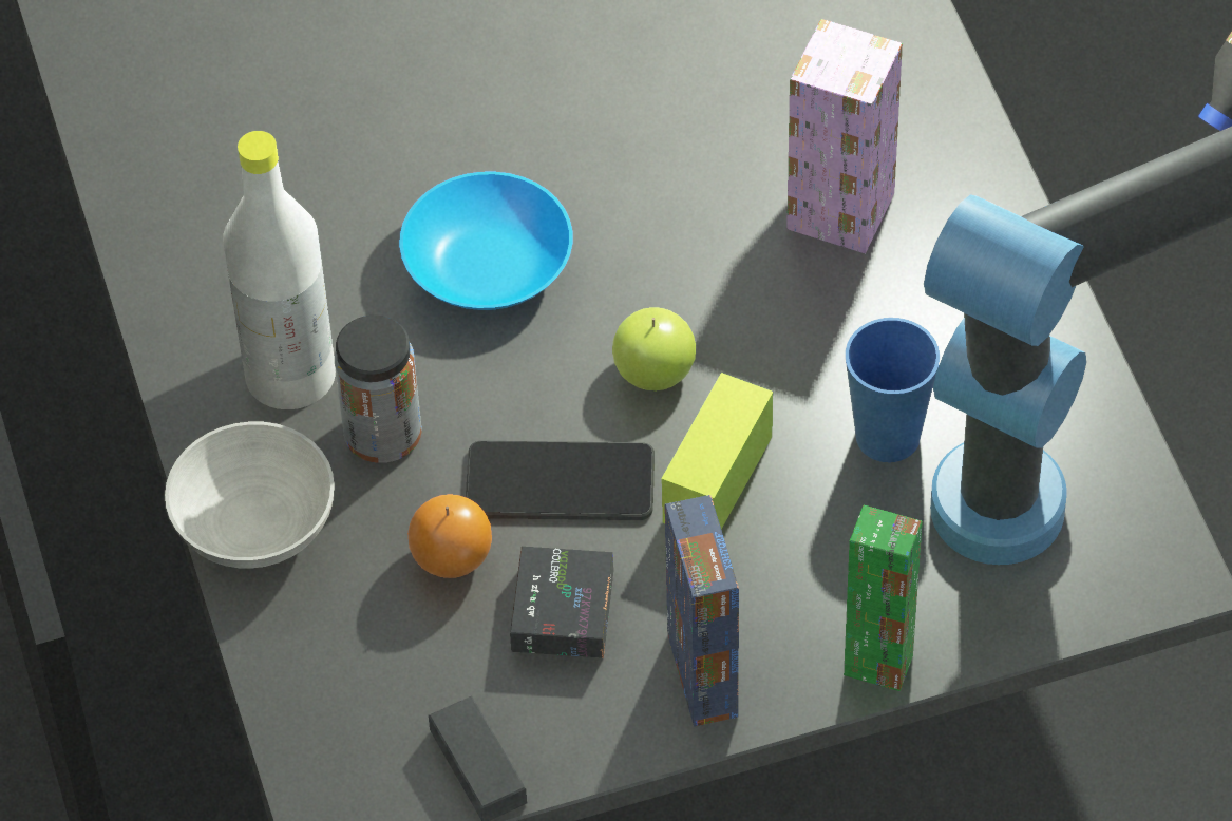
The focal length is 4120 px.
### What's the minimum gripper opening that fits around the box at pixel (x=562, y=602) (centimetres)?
~8 cm

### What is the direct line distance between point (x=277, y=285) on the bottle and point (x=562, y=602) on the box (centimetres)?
~34 cm

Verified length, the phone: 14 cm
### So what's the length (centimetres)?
14 cm

